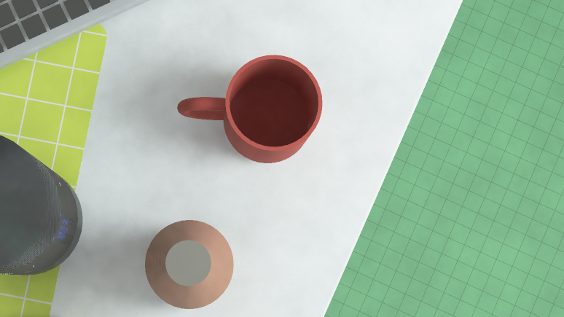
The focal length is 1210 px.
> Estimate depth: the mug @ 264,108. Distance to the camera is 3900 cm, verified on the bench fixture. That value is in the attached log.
Roughly 99.1 cm. The 3900 cm figure must have the wrong number or unit.
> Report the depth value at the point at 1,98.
98.2 cm
